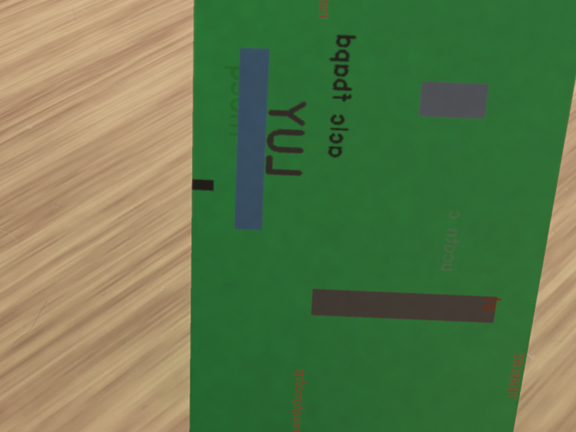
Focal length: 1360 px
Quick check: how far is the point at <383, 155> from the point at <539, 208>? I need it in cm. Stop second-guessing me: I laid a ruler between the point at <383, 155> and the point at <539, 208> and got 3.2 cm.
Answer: 3.2 cm
